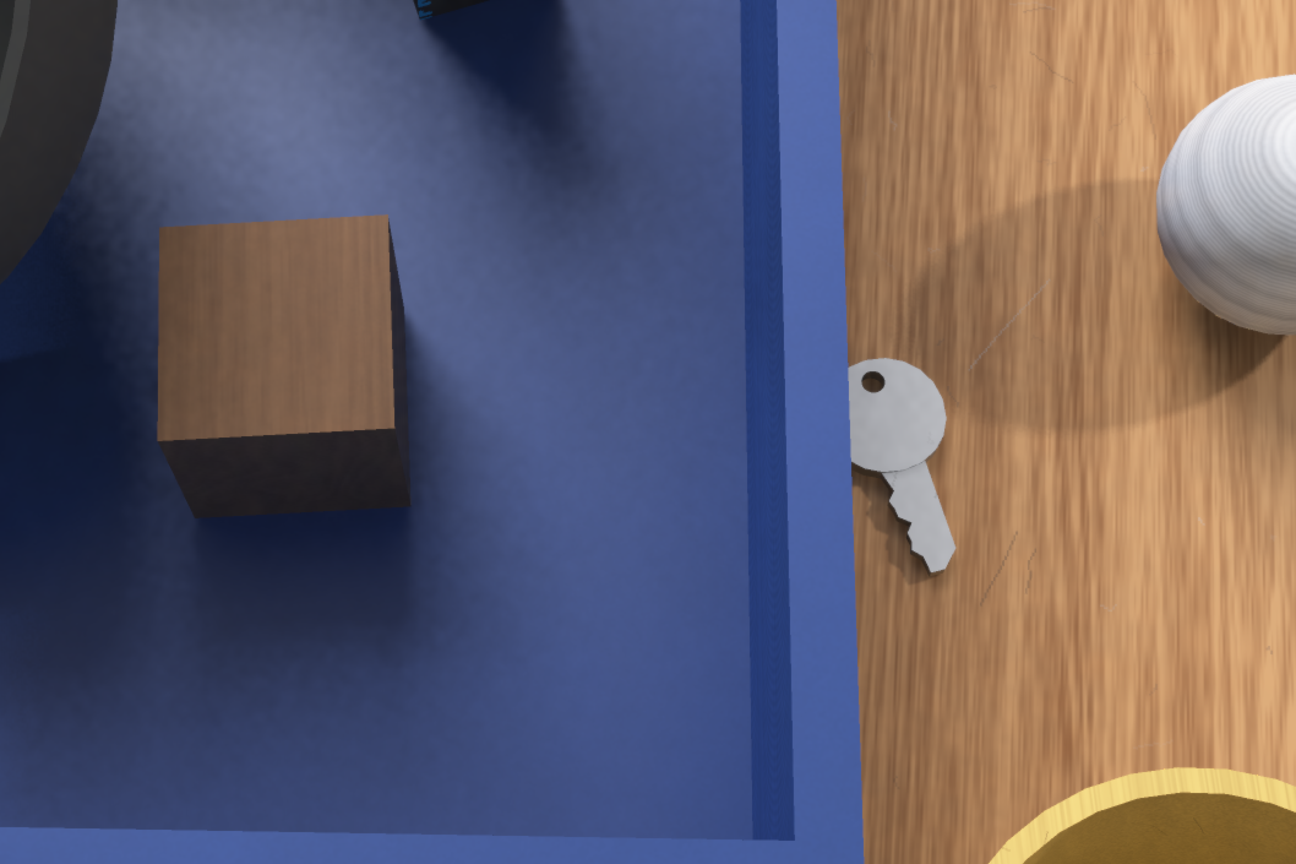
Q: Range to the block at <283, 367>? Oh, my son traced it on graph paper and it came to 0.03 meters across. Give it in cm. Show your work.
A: Real span = 3.0 cm (as stated)
Endpoints: (158, 373), (405, 360)
Span in the image = sqrt((405 - 158)^2 + (373 - 360)^2) = 247 px
Focal length: about 2290 px
Depth = focal length * real span / span in the image = 2290 * 3.0 / 247 = 27.8 cm
